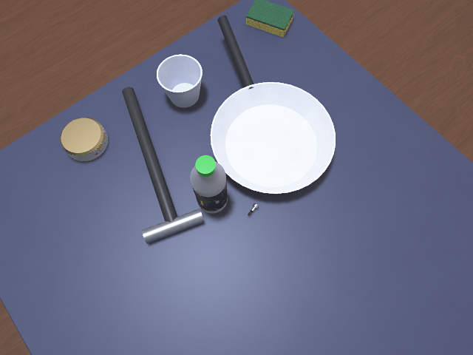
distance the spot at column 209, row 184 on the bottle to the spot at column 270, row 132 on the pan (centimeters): 23.6
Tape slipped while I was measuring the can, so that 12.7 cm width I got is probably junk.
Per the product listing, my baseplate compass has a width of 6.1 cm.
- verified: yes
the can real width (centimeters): 8.8
